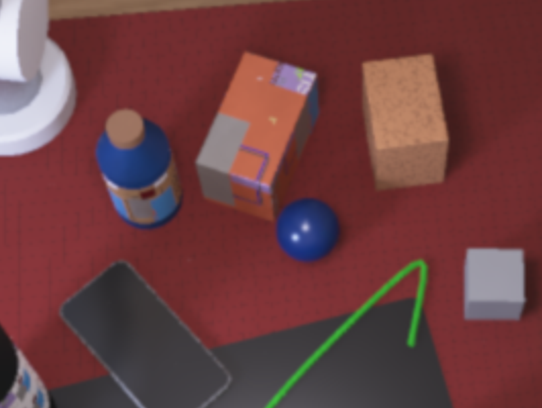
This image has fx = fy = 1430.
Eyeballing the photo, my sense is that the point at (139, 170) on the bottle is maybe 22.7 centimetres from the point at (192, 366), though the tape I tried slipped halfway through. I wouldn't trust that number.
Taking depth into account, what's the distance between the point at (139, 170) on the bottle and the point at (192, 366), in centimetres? Approximately 17.6 centimetres
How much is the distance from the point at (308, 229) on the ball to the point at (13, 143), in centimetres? Approximately 28.8 centimetres
